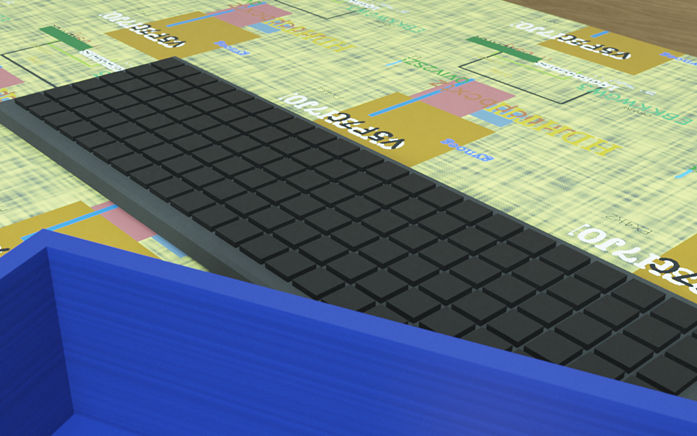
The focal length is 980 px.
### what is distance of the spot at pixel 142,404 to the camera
34.4 cm

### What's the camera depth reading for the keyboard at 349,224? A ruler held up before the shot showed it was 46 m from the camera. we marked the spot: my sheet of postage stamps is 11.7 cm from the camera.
About 46.4 cm, going by the photo. Is 46 m a typo?

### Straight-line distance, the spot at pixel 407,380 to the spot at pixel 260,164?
24.8 cm

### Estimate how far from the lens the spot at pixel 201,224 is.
46.3 cm

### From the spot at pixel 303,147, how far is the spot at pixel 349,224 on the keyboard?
8.4 cm

